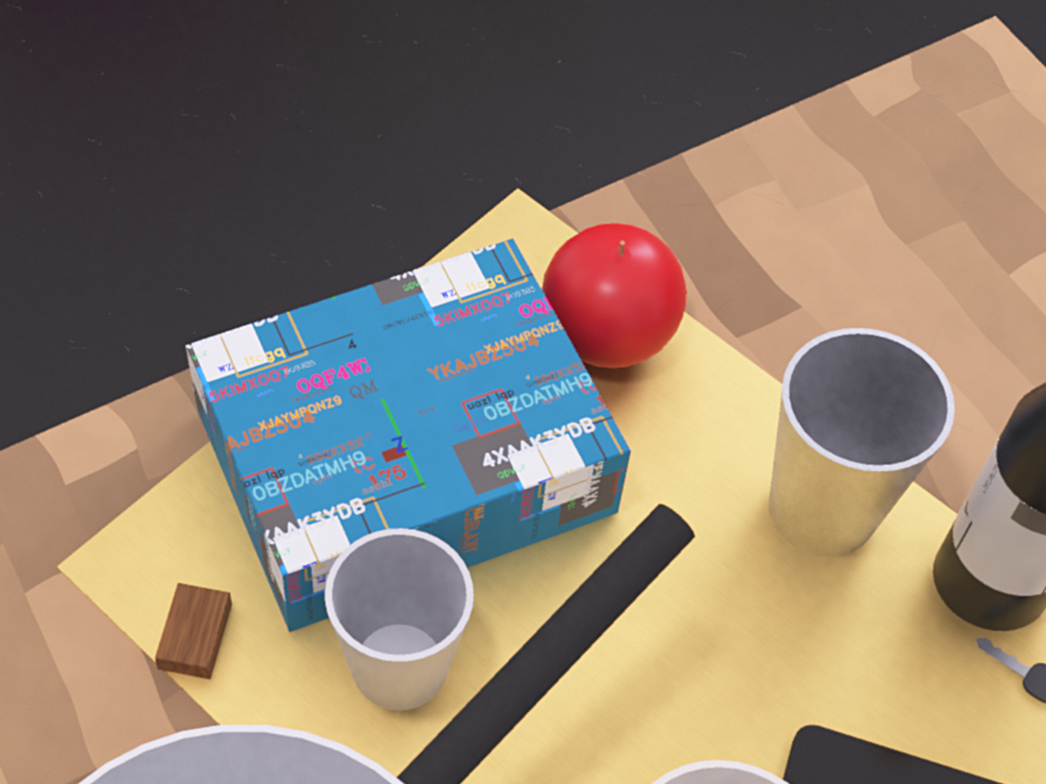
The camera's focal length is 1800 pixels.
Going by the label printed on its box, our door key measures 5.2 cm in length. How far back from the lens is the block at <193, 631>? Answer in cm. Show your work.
True span ≈ 4.6 cm
Edges: (181, 673), (206, 587)
Span in the image = √((206 - 181)² + (673 - 587)²) = 90 px
Depth = focal length × true span / span in the image = 1800 × 4.6 / 90 = 92.0 cm
